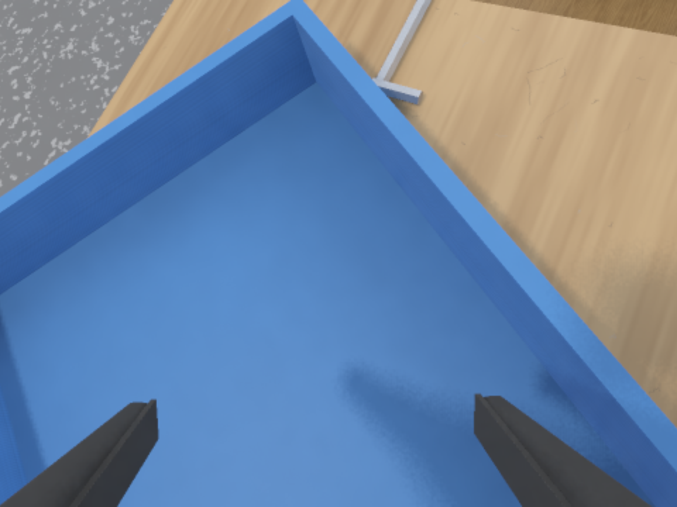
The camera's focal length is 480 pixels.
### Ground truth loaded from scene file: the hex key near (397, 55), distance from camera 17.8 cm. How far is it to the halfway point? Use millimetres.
That comes to 89 mm.

